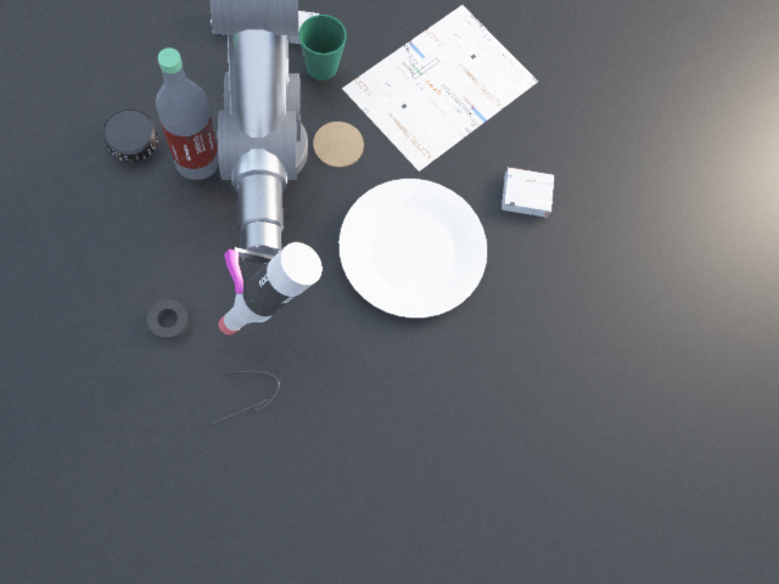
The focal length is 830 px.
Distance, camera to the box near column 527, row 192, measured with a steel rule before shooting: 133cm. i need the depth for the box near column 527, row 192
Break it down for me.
Depth = 133.0 cm, as given
So the depth is 133.0 cm.
